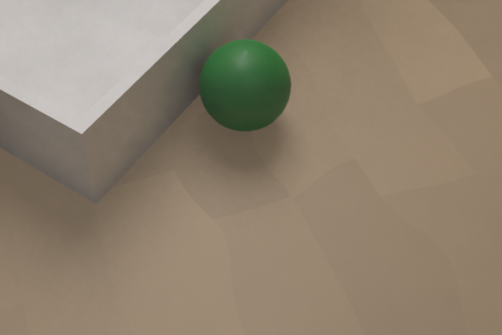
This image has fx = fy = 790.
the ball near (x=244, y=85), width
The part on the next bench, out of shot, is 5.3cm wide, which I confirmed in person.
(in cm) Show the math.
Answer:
Depth ≈ 33.0 cm
Opposite edges: (199, 85), (290, 85)
Size in the image = 290 − 199 = 91 px
Real size = depth × size in the image / focal length = 33.0 × 91 / 790 = 3.8 cm
